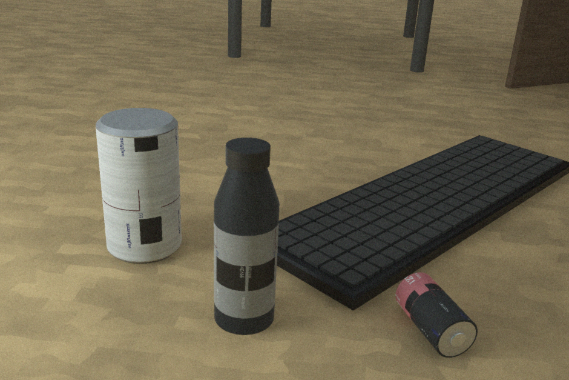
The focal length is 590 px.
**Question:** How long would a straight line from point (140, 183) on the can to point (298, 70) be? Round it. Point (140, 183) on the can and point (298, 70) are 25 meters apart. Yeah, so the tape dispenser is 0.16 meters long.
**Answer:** 25 meters can't be right. It looks like about 0.74 meters.

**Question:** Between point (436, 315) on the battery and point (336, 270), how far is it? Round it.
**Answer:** 0.1 meters

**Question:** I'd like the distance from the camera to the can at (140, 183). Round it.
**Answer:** 0.48 meters

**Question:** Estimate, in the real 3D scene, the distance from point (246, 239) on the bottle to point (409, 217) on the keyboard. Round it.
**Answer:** 0.23 meters

